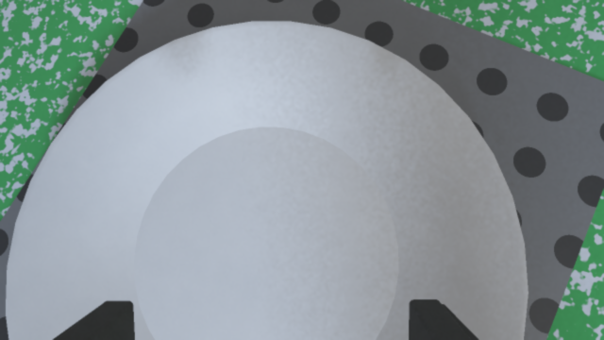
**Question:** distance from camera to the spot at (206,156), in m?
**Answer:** Around 0.19 m

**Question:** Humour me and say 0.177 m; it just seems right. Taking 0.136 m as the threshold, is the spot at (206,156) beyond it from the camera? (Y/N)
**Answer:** Y

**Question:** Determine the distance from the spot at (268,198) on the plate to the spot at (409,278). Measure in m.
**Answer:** Around 0.077 m

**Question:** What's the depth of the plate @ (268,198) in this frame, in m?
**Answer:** Around 0.183 m

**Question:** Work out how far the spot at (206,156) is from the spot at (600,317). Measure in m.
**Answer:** Around 0.204 m

